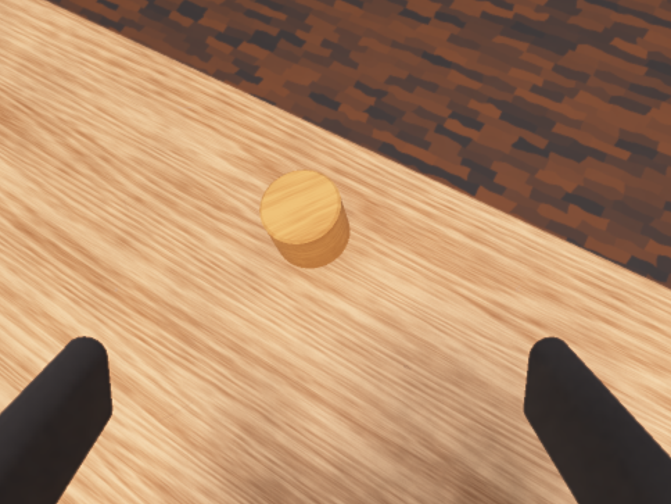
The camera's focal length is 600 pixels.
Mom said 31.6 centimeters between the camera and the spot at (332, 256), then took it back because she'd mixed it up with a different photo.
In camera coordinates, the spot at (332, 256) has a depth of 28.5 centimeters.
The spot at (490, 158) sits 116.9 centimeters from the camera.
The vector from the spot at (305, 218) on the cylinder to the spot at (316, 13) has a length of 123.9 centimeters.
